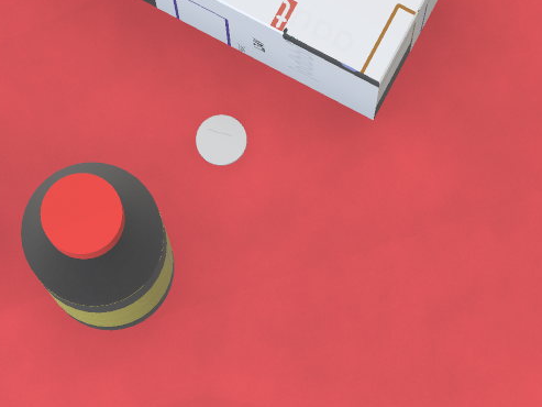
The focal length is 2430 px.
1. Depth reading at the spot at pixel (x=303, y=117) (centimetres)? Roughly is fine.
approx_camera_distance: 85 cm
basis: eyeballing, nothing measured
104
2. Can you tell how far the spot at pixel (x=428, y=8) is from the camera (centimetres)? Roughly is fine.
101
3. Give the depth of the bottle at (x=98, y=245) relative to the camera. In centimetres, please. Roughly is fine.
89
